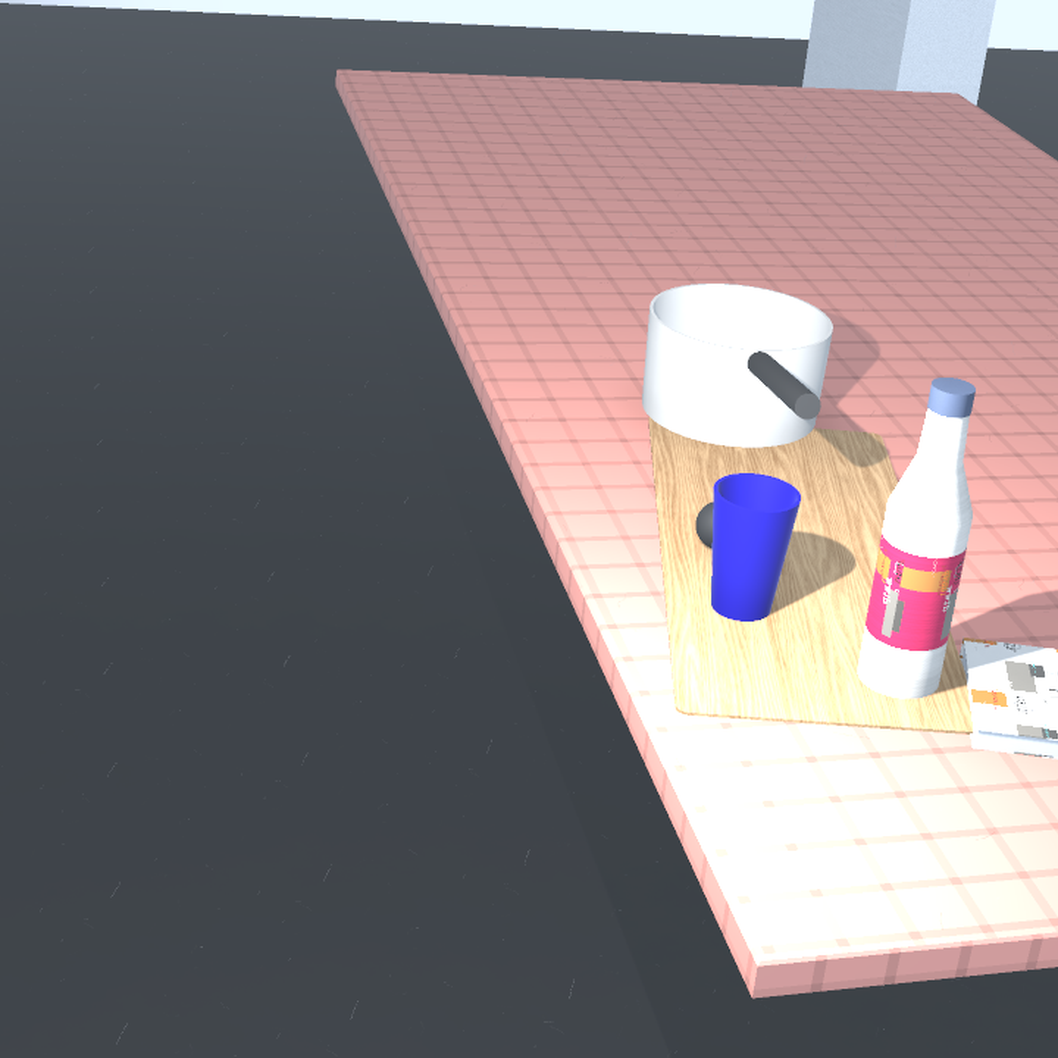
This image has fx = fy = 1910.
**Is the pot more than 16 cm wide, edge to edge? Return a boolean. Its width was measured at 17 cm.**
True

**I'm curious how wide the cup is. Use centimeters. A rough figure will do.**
6 cm.

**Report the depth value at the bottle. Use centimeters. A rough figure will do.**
139 cm.

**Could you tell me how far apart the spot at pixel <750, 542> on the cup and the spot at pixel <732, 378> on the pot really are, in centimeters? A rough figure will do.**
34 cm.

